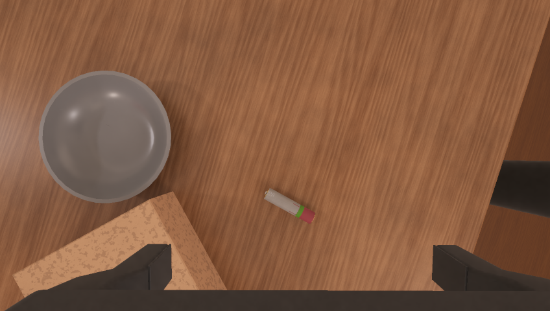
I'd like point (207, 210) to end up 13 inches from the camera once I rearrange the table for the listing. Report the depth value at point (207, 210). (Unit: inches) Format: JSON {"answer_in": 10}
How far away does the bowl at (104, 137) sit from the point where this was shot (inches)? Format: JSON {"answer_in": 9.9}
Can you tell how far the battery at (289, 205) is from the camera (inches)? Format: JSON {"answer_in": 9.6}
